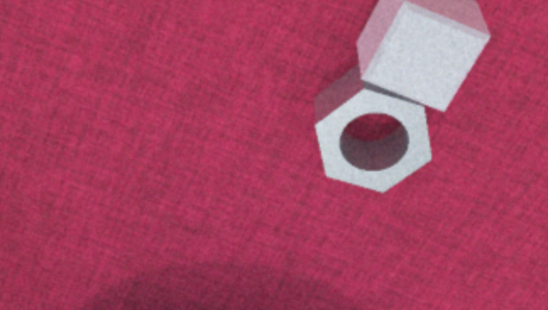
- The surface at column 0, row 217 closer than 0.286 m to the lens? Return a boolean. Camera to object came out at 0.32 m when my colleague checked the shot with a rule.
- false
